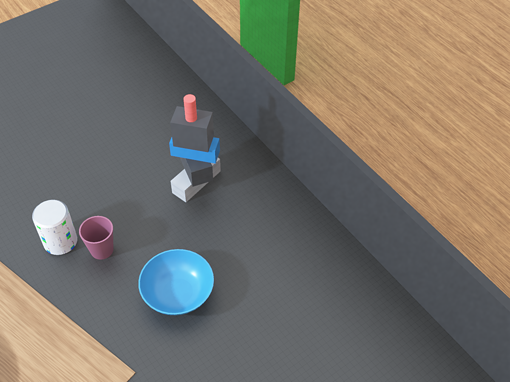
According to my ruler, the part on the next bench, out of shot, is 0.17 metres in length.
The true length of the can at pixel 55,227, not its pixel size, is 0.12 metres.
